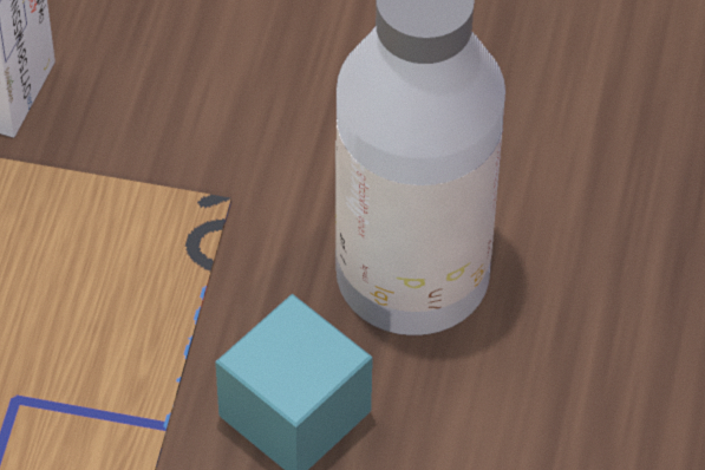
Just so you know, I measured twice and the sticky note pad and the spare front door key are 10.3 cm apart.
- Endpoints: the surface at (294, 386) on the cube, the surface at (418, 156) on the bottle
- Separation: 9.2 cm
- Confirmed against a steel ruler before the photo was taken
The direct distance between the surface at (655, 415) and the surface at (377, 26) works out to 18.4 cm.
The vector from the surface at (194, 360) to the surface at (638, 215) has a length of 17.2 cm.
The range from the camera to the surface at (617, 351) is 97.5 cm.
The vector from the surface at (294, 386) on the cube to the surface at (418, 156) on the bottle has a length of 9.2 cm.
